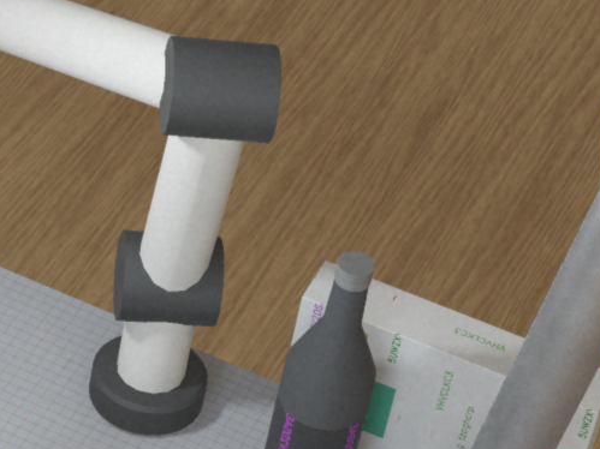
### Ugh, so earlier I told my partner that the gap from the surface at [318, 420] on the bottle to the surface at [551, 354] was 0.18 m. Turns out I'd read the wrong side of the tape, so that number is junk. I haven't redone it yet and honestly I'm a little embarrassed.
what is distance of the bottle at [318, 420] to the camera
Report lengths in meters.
2.43 meters, roughly.

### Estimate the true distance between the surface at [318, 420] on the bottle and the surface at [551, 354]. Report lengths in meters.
roughly 0.33 meters

